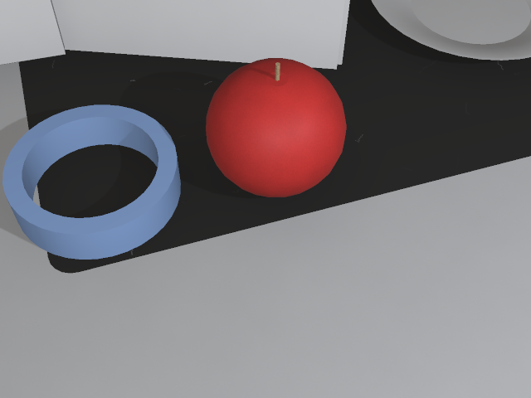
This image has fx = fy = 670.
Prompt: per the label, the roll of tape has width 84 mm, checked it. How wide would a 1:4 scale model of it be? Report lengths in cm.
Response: 2.1 cm

